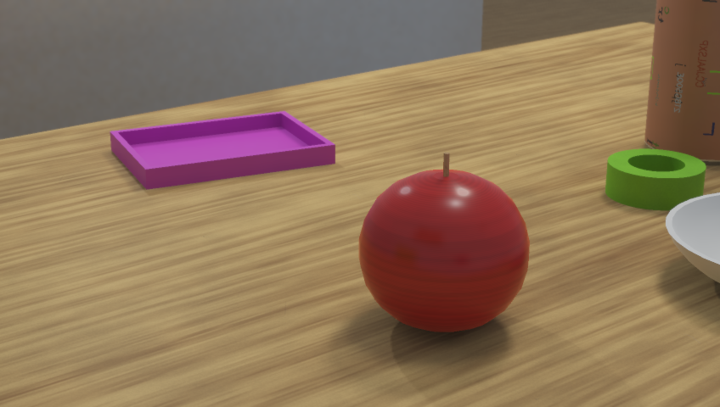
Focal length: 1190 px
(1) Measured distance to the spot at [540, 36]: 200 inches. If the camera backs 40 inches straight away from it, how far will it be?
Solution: 240 inches
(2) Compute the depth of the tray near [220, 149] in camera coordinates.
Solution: 35.3 inches
